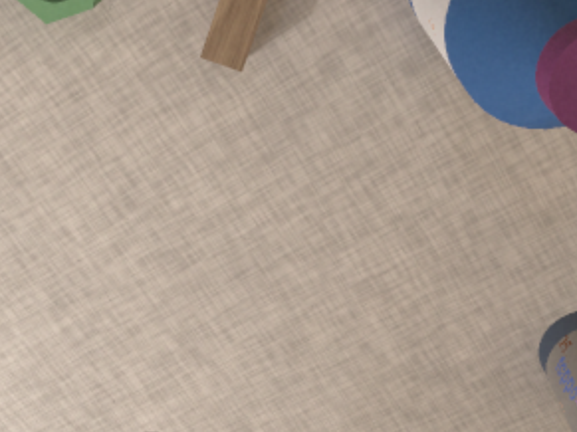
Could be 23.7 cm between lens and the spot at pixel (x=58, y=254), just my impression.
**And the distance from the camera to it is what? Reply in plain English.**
Somewhere near 43.5 cm.

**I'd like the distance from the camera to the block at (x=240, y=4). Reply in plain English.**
The block at (x=240, y=4) sits about 36.1 cm away.

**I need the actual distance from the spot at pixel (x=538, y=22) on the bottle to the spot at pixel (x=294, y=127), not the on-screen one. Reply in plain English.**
I'd say 17.9 cm.

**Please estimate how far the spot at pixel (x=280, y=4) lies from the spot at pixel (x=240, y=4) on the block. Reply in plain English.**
Just about 2.8 cm.

